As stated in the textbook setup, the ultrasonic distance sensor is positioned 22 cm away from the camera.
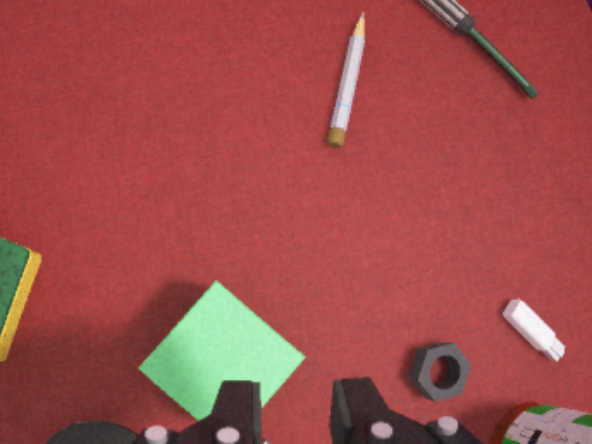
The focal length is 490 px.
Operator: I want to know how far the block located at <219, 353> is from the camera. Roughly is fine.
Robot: Approx. 22 cm.
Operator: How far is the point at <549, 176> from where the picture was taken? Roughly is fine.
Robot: Approx. 33 cm.
